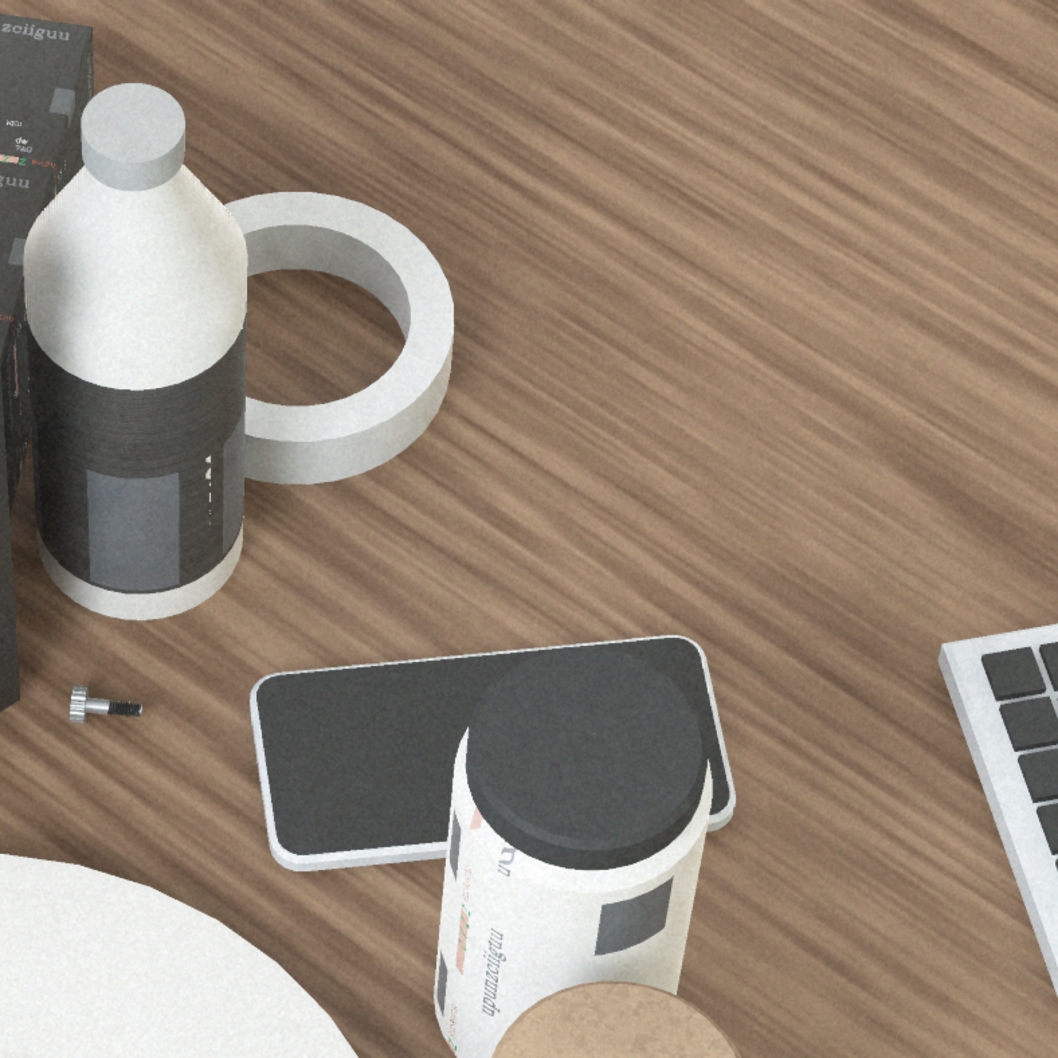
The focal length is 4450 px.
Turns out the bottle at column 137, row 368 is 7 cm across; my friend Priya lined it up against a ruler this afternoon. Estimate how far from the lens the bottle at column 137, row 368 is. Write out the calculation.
Real size: about 7.0 cm (as stated)
Edge pixels: (27, 351), (245, 351)
Size in pixels = 245 - 27 = 218 px
Depth = focal length * real size / size in pixels = 4450 * 7.0 / 218 = 142.9 cm
